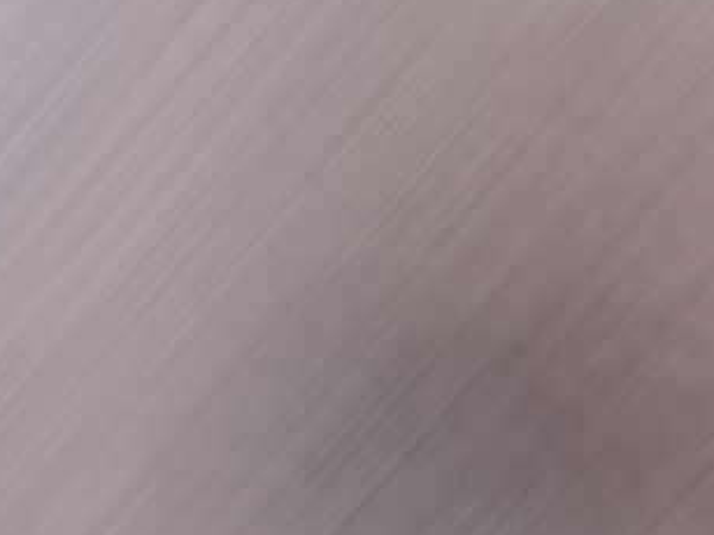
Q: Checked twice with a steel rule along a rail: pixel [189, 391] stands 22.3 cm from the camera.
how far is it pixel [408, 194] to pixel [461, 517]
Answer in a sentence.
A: It comes to 5.5 cm.
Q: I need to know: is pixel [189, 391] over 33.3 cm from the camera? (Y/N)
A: N
